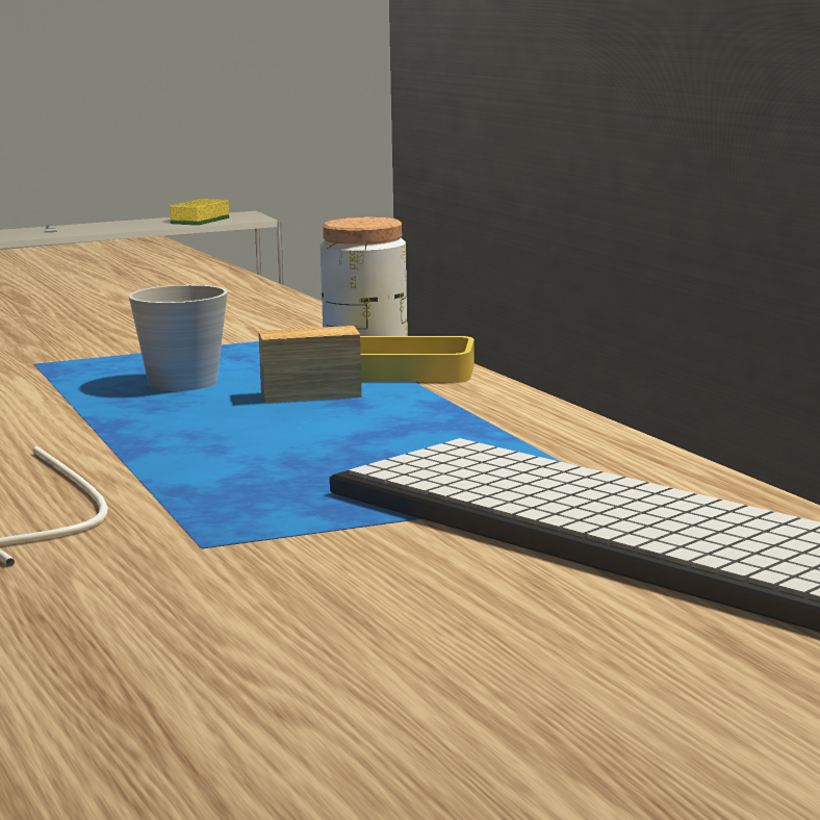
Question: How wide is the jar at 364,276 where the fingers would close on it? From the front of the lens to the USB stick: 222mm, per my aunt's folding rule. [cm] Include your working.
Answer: Depth ≈ 163.1 cm
Endpoints: (322, 277), (405, 276)
Apparent span = sqrt((405 - 322)^2 + (277 - 276)^2) = 83 px
Focal length ≈ 1770 px
True span = depth * apparent span / focal length = 163.1 * 83 / 1770 = 7.6 cm
